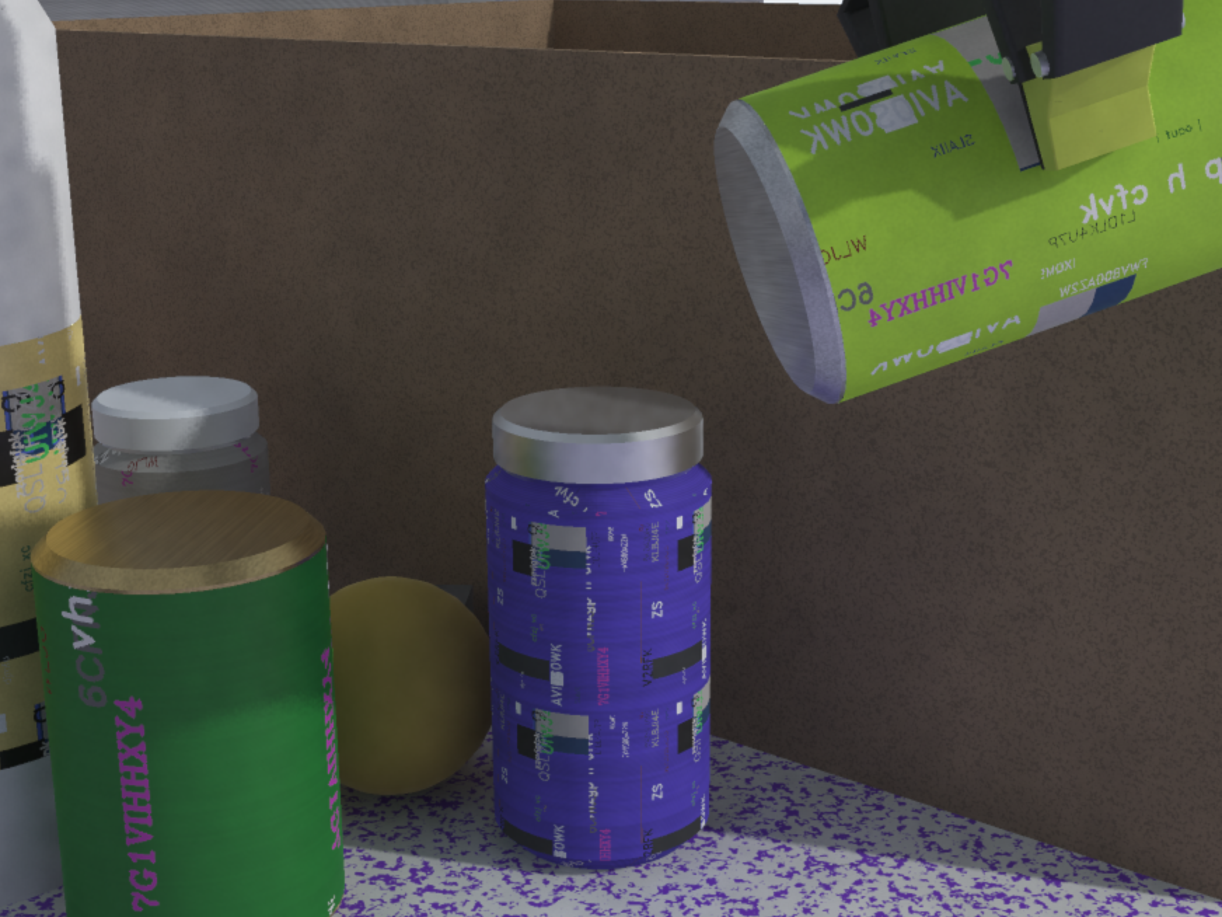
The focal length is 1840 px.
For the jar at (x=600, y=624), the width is 6.2cm.
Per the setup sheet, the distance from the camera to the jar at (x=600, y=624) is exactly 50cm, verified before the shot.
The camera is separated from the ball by 54cm.
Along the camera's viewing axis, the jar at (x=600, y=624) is 50cm out.
